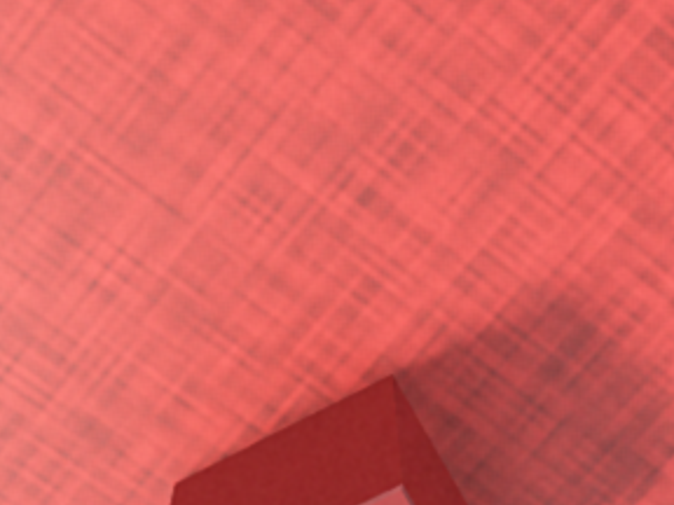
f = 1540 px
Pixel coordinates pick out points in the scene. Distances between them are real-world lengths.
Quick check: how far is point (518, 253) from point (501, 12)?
About 1.9 inches, straight-line.
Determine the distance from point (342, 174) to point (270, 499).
~2.5 inches
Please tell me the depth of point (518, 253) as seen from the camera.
It's roughly 11.9 inches from the lens.
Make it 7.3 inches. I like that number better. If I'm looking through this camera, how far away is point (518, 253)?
It's about 11.9 inches away.
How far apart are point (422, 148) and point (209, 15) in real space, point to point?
~1.8 inches
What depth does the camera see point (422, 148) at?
It's 11.6 inches away.
